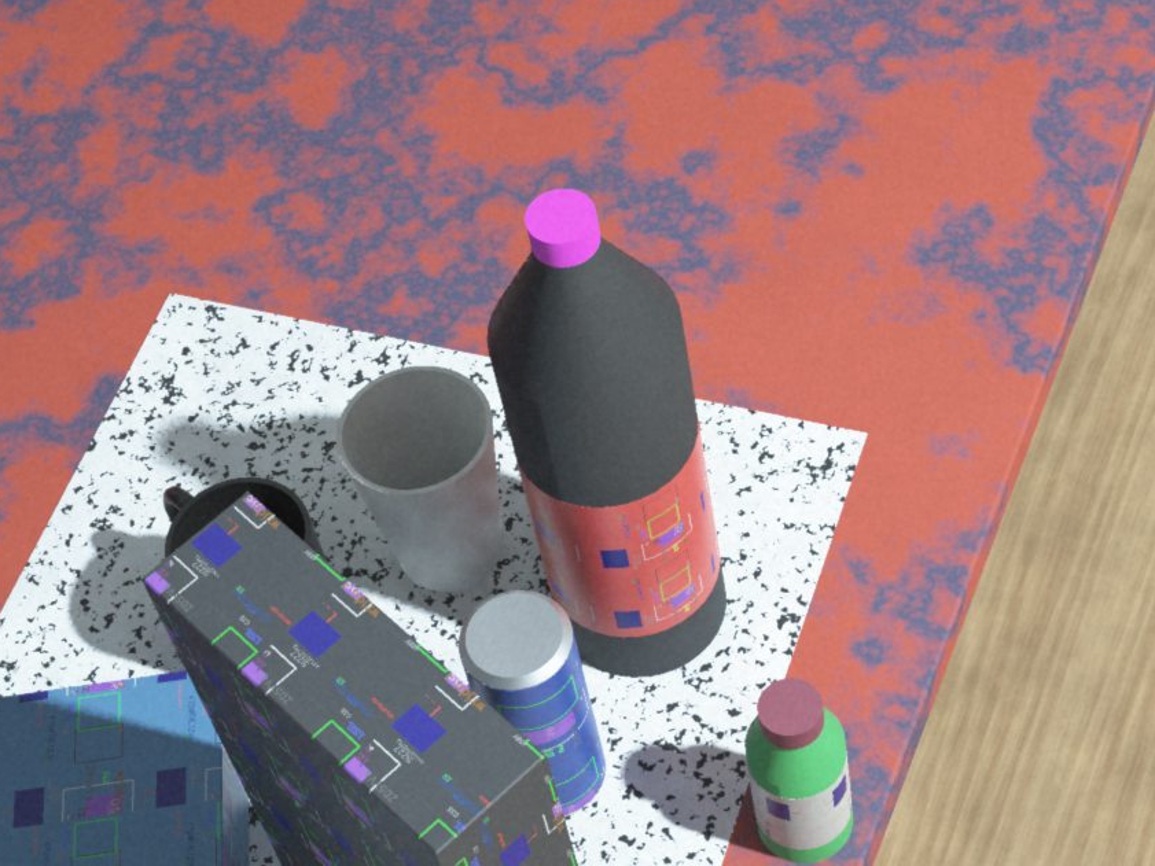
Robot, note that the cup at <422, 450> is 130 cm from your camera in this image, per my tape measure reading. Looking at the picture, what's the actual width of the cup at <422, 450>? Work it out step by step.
Depth = 130.0 cm (from the question)
Opposite edges: (355, 484), (496, 473)
Apparent size = sqrt((496 - 355)^2 + (484 - 473)^2) = 141 px
Focal length ≈ 2670 px
Actual size = depth * apparent size / focal length = 130.0 * 141 / 2670 = 6.9 cm
